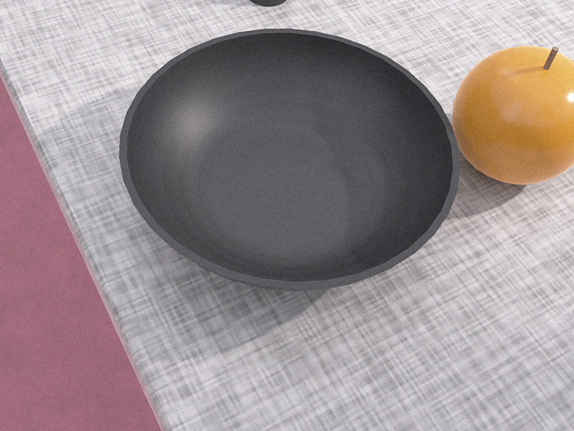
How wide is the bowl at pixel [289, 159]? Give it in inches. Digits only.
5.3
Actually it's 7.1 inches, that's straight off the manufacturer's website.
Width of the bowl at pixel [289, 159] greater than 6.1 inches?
yep
